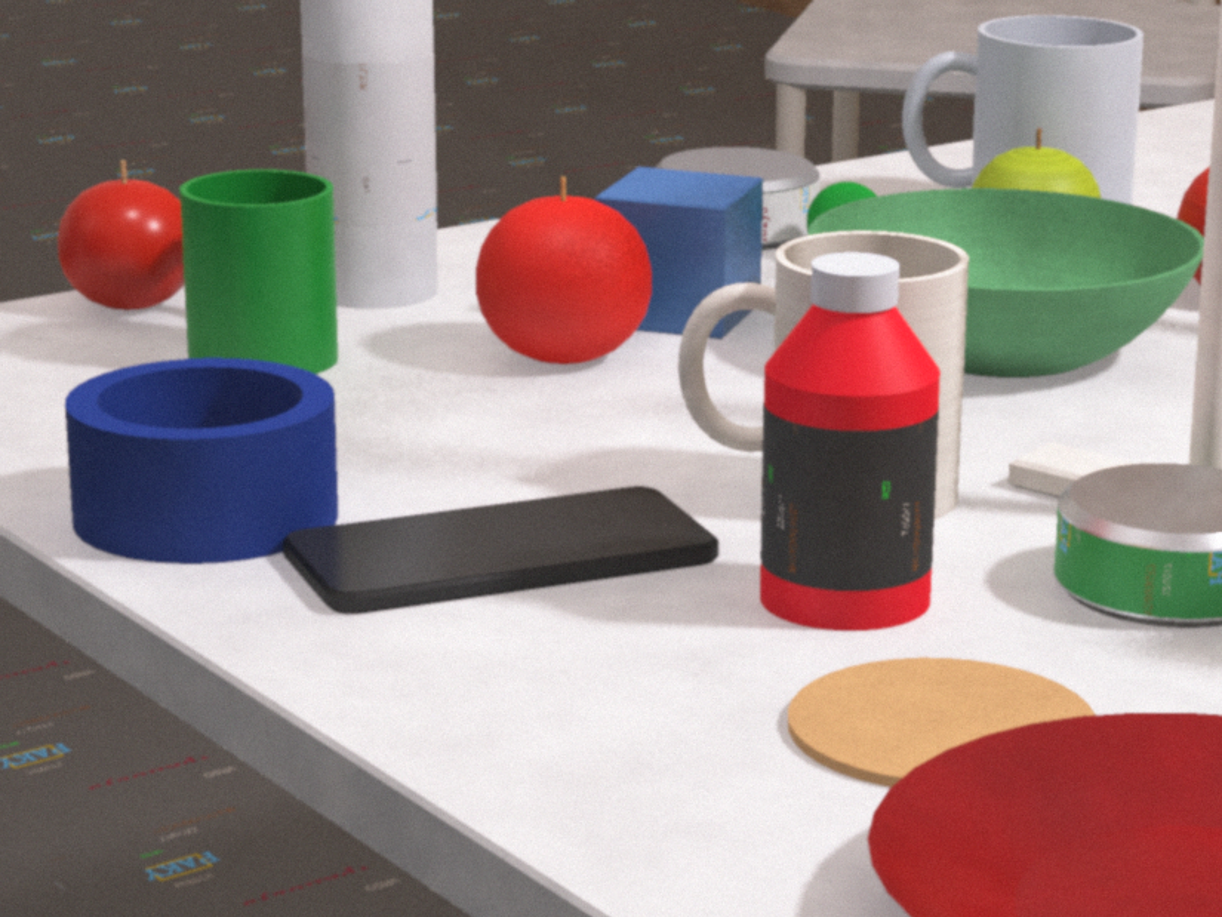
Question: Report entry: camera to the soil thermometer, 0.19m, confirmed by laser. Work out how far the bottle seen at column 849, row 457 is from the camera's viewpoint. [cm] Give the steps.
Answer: True size ≈ 6.0 cm
Endpoints: (763, 439), (936, 445)
Size in pixels = sqrt((936 - 763)^2 + (445 - 439)^2) = 173 px
Focal length ≈ 3110 px
Distance from the camera = focal length * true size / size in pixels = 3110 * 6.0 / 173 = 107.9 cm
